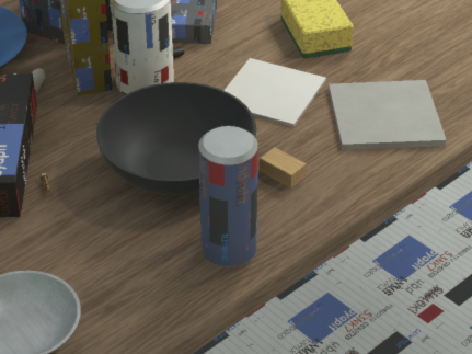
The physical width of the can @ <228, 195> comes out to 5 cm.
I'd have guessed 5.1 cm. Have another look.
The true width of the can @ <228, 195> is 5 cm.
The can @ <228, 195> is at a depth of 104.1 cm.
